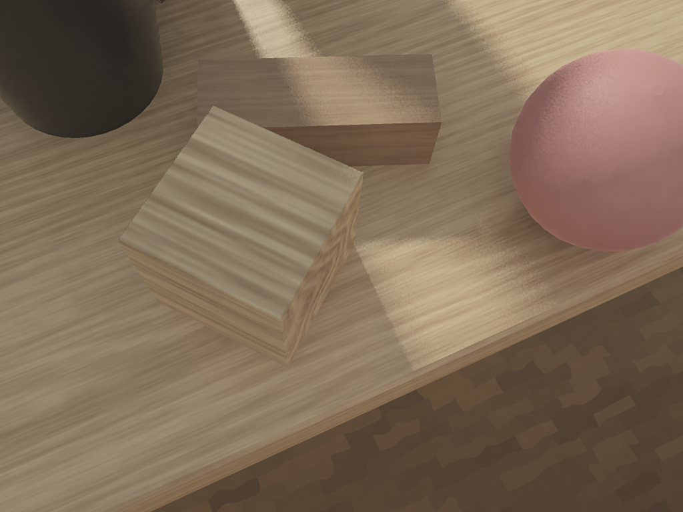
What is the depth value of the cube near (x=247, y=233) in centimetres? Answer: Around 18.8 cm.
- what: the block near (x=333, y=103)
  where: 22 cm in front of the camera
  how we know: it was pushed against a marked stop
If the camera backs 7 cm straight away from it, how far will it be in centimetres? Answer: Going by the figure you gave, it's 29 cm.
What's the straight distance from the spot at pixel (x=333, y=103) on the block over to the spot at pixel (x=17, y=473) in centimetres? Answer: It comes to 14.8 cm.
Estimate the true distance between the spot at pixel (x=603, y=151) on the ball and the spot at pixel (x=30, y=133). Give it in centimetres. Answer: I get 19.4 cm.
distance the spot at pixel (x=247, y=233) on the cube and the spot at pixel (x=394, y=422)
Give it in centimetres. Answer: Straight line: 86.7 cm.
